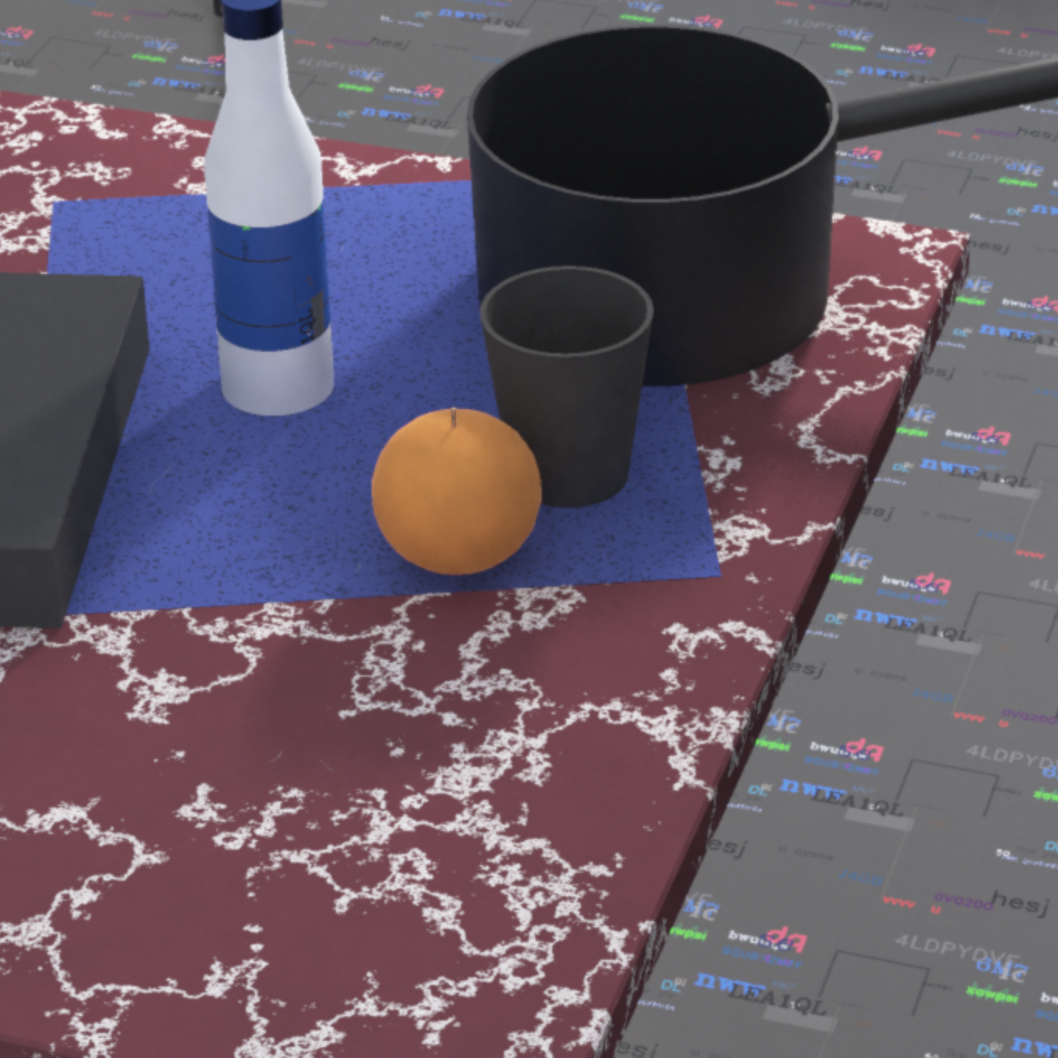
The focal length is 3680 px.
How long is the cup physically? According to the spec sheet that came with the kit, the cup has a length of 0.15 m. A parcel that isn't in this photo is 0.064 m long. 0.15 m
